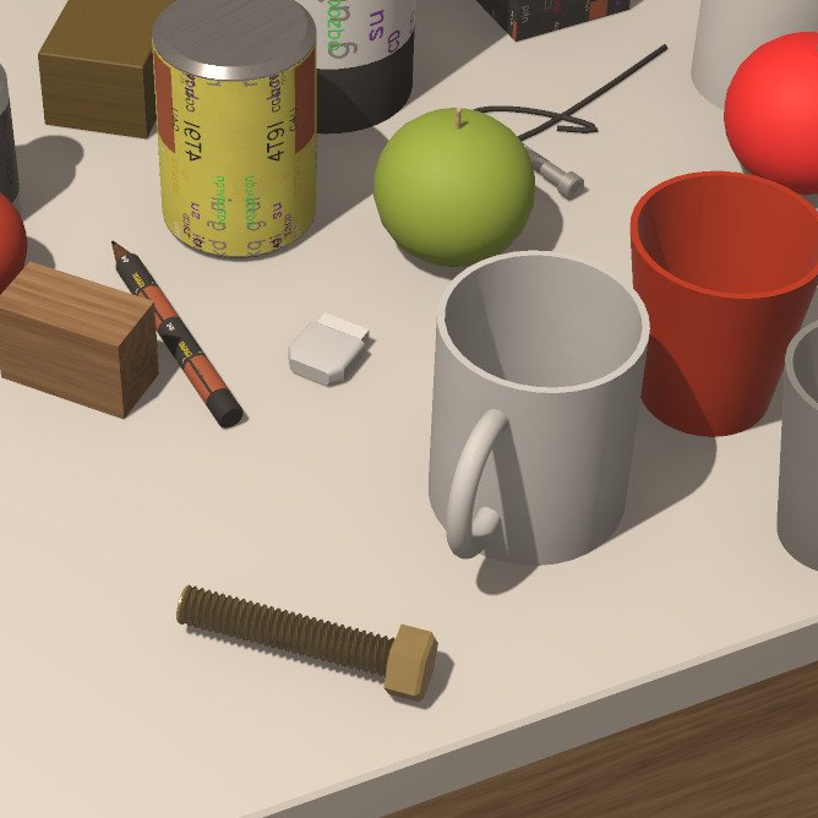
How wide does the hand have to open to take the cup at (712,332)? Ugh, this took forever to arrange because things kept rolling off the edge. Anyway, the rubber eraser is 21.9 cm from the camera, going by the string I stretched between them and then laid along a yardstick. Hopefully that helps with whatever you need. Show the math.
Depth ≈ 88.5 cm
Endpoints: (632, 268), (795, 334)
Size in pixels = √((795 - 632)² + (334 - 268)²) = 176 px
Focal length ≈ 2150 px
Real size = depth · size in pixels / focal length = 88.5 · 176 / 2150 = 7.2 cm
